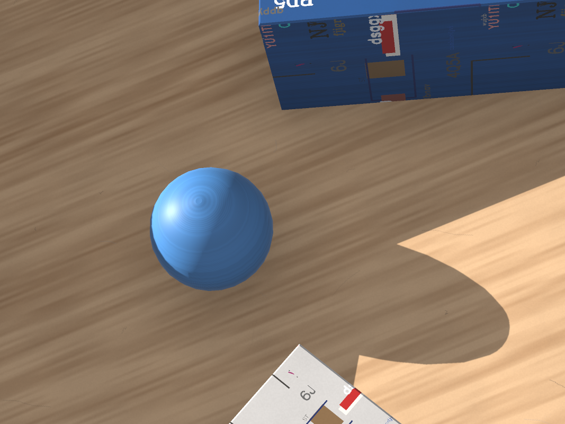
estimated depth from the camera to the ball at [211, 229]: 0.521 m.
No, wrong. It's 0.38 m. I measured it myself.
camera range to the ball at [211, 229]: 0.38 m.
